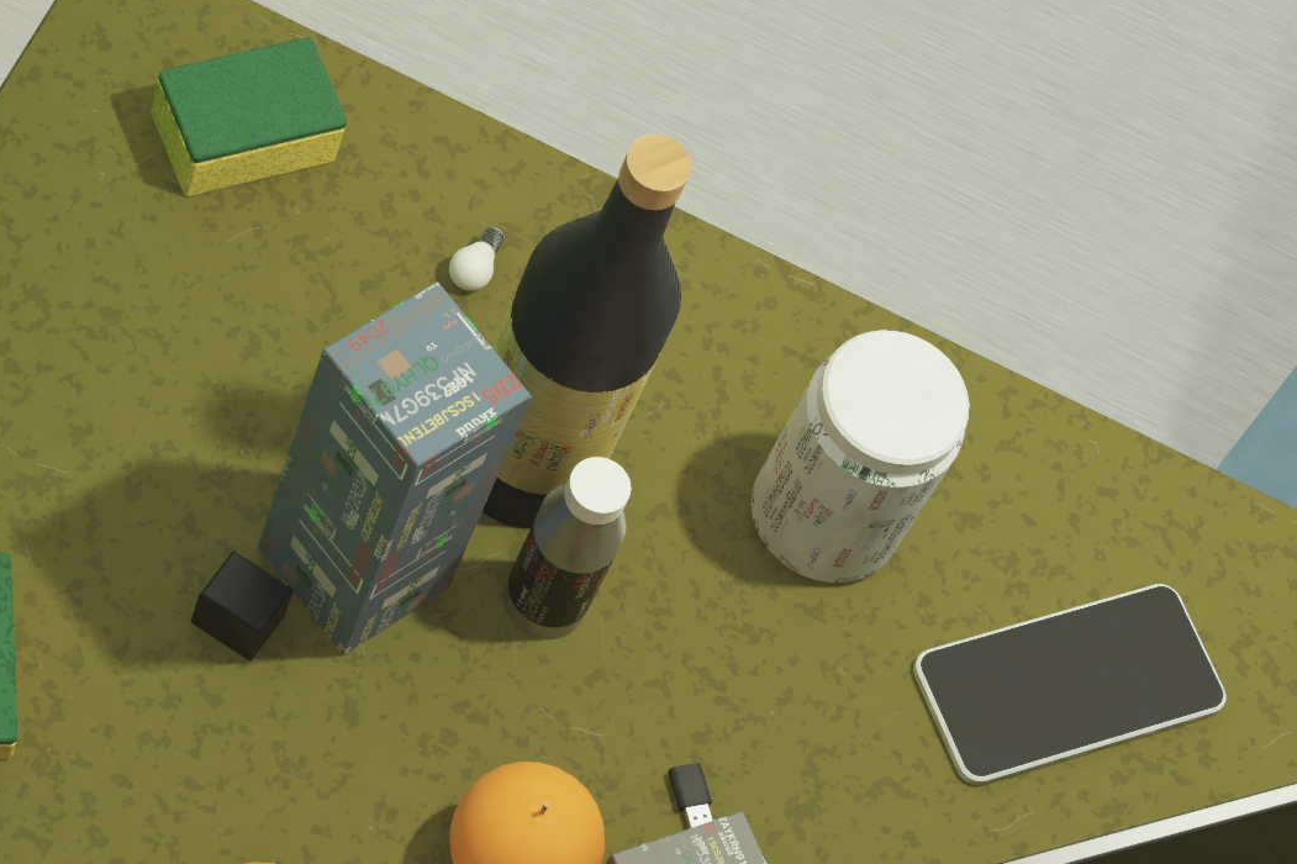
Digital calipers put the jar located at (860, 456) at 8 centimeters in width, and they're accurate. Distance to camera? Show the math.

Actual span = 8.0 cm (given)
Edge pixels: (792, 413), (927, 499)
Span in pixels = √((927 - 792)² + (499 - 413)²) = 160 px
Focal length ≈ 4020 px
Distance = focal length · actual span / span in pixels = 4020 · 8.0 / 160 = 201.0 cm
